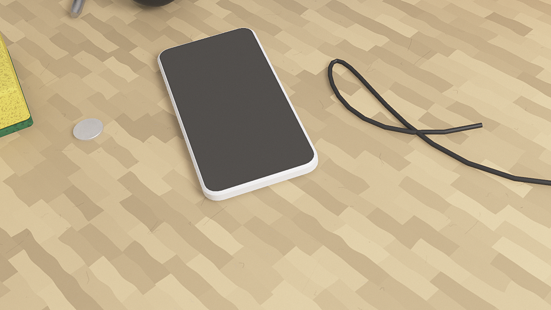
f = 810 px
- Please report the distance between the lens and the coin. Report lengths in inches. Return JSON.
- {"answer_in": 22.3}
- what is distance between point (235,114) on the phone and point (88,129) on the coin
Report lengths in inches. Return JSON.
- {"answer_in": 4.1}
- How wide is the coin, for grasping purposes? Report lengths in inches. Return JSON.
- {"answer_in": 0.8}
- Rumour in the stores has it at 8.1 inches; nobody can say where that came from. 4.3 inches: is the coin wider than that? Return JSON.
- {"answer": false}
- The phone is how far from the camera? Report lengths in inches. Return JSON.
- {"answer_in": 21.7}
